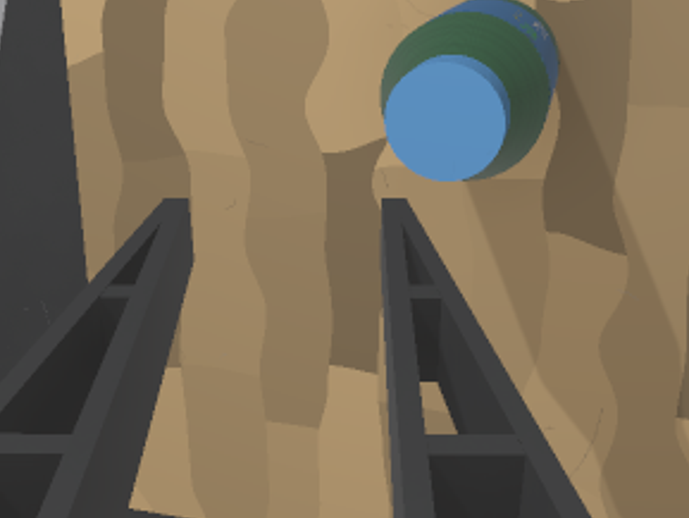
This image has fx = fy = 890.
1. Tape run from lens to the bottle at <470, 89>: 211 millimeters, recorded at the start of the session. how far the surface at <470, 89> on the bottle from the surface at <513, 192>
112 millimeters
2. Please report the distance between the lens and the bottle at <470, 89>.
211 millimeters
